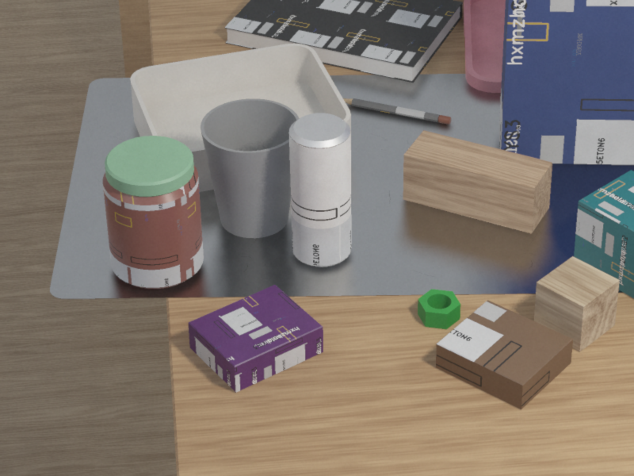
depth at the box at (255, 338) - 1.53 metres.
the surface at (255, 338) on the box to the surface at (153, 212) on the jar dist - 0.14 metres.
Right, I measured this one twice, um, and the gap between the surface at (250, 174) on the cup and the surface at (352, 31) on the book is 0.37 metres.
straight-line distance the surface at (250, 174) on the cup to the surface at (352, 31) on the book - 0.37 metres.
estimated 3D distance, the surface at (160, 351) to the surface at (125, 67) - 0.61 metres.
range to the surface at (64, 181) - 3.35 metres.
